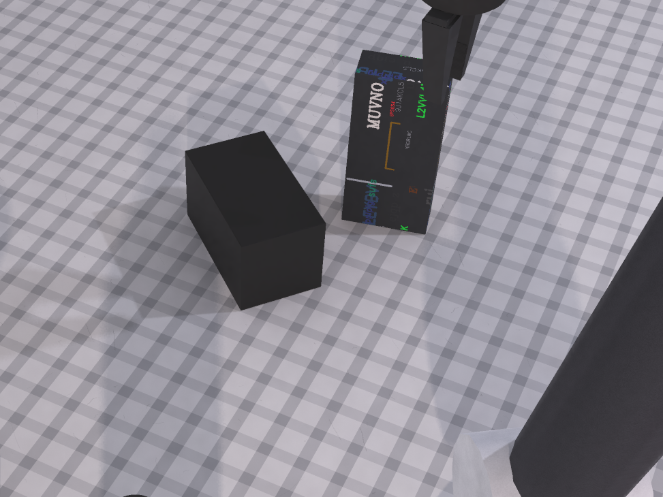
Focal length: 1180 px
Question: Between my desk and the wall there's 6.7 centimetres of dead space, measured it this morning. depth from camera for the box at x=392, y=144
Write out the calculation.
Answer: Real size ≈ 8.9 cm
Edge pixels: (349, 134), (440, 149)
Size in pixels = √((440 − 349)² + (149 − 134)²) = 92 px
Depth = focal length × real size ÷ size in pixels = 1180 × 8.9 ÷ 92 = 114.2 cm
